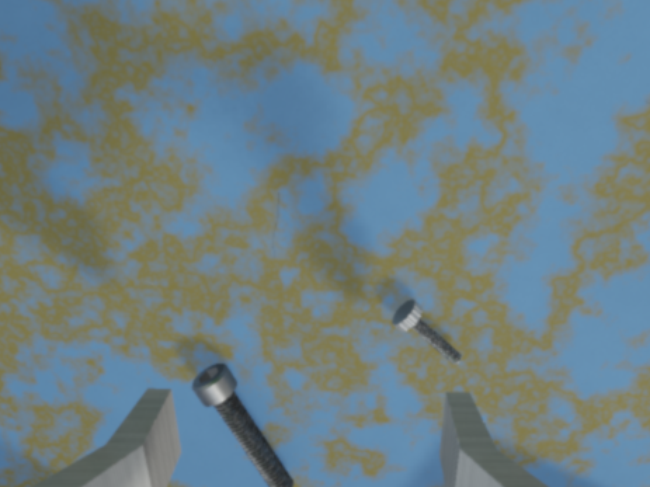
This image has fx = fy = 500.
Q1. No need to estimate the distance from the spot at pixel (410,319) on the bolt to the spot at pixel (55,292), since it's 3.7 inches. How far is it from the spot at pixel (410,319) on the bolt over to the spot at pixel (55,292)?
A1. 3.7 inches.

